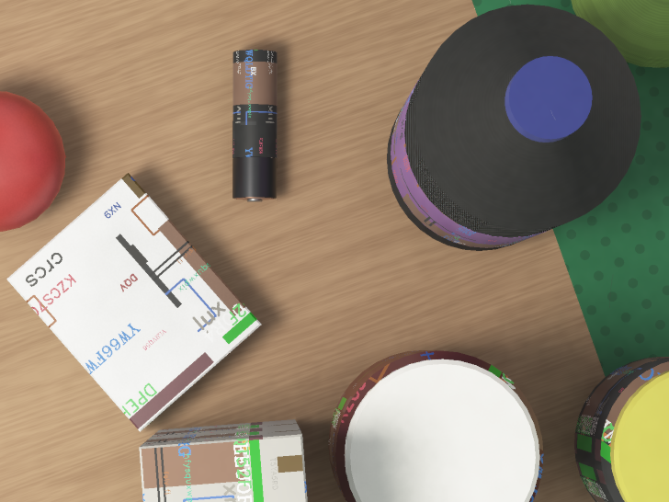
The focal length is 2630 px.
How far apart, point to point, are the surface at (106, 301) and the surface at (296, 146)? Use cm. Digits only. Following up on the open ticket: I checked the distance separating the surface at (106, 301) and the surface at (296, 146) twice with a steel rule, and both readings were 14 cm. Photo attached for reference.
14

